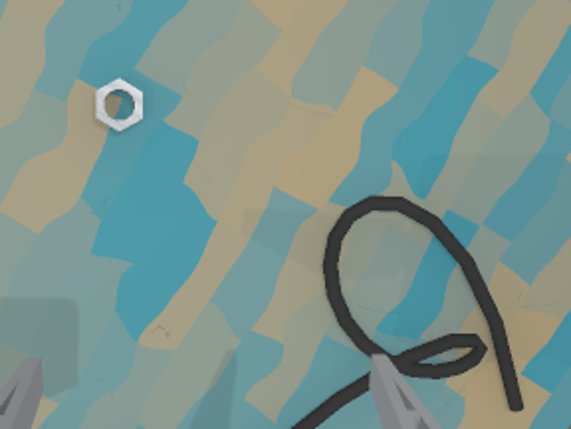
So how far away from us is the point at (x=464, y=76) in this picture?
30.6 centimeters
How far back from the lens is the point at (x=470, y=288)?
31.5 centimeters
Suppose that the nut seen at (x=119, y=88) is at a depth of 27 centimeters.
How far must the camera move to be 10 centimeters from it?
17 centimeters
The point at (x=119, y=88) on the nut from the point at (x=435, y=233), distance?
13.3 centimeters
